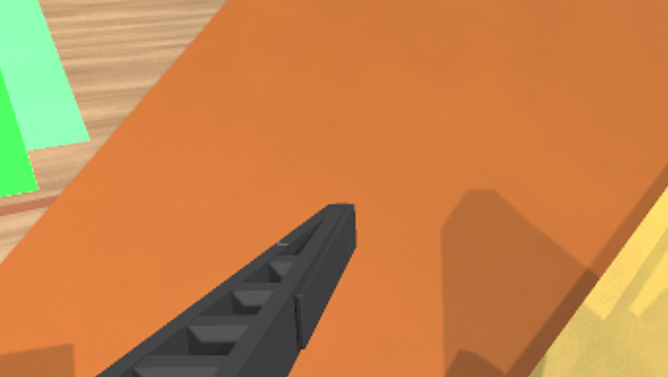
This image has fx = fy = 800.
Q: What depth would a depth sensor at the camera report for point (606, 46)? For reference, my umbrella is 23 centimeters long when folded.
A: 28.4 centimeters
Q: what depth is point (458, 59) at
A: 25.9 centimeters
